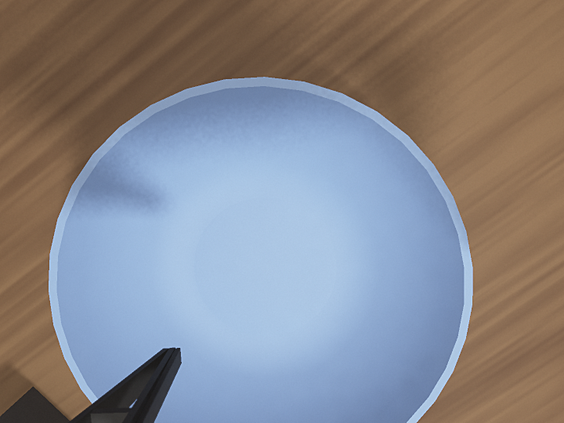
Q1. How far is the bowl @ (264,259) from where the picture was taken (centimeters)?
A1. 18cm

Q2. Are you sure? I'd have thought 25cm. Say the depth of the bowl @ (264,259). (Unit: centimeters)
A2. 18cm

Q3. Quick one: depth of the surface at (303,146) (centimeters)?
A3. 16cm

